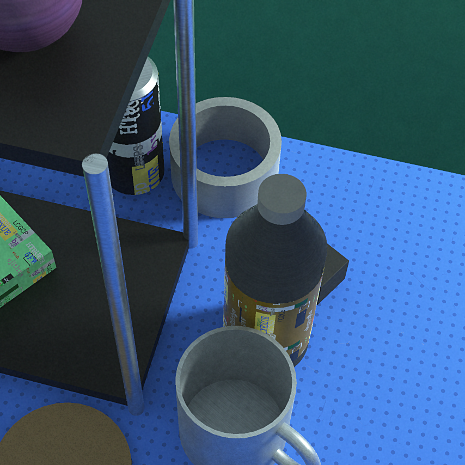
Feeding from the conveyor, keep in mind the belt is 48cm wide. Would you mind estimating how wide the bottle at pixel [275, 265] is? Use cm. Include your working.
Distance from the camera ≈ 63.6 cm
Edges: (225, 257), (322, 277)
Size in the image = sqrt((322 - 225)^2 + (277 - 257)^2) = 99 px
Focal length ≈ 950 px
Real size = distance from the camera * size in the image / focal length = 63.6 * 99 / 950 = 6.6 cm
